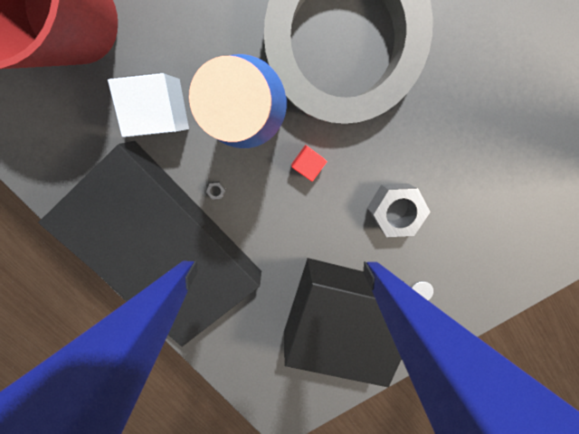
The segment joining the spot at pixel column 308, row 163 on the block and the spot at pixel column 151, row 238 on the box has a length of 13.1 centimeters.
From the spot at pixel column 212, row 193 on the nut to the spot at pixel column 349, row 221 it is 11.6 centimeters.
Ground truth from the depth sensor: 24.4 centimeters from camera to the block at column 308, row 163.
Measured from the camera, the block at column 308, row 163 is 24.4 centimeters away.
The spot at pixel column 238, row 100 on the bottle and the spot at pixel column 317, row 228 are 17.2 centimeters apart.
